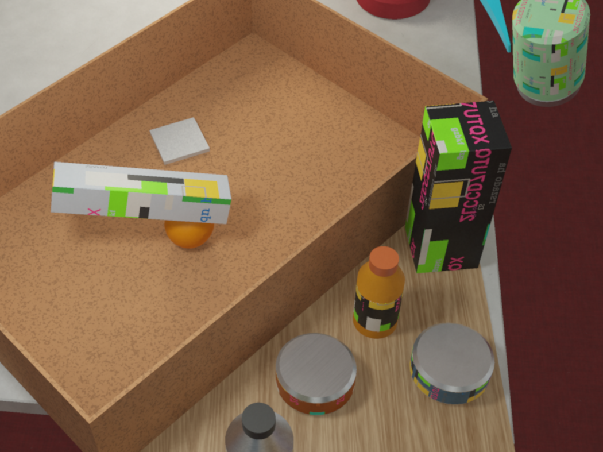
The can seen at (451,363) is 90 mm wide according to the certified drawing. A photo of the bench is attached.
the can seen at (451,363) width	90 mm
